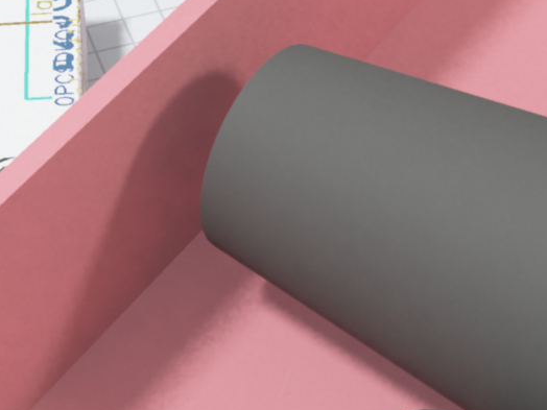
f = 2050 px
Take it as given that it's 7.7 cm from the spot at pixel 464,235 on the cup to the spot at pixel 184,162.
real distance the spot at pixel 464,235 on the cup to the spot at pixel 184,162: 7.7 cm
